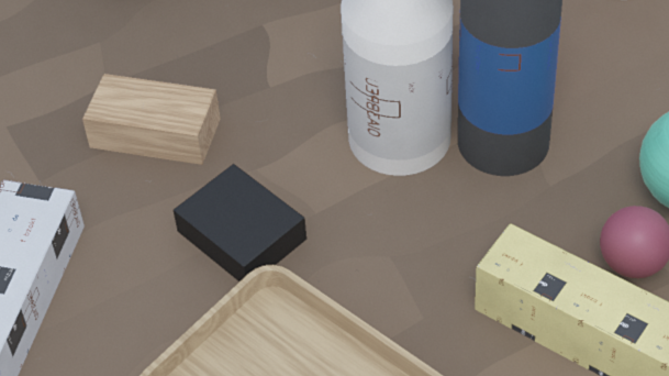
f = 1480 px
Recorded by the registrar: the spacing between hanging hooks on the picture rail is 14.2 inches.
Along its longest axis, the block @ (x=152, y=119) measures 3.2 inches.
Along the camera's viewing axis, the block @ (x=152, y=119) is 37.2 inches out.
